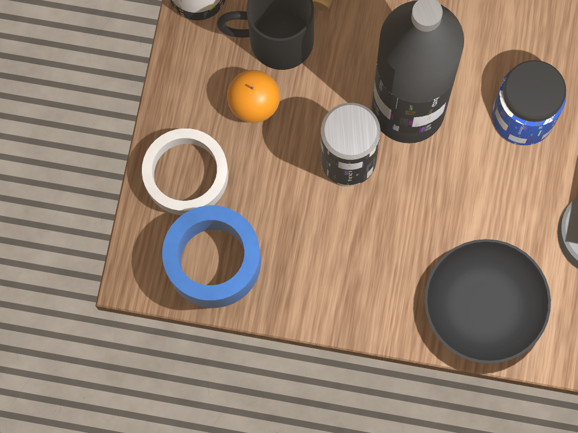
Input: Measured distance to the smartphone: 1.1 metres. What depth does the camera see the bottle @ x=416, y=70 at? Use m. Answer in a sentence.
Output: Seen from the camera, the bottle @ x=416, y=70 lies at a depth of 1.54 metres.
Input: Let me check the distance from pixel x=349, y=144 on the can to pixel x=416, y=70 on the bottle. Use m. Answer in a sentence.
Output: Measured in 3D, the distance from pixel x=349, y=144 on the can to pixel x=416, y=70 on the bottle is 0.14 metres.
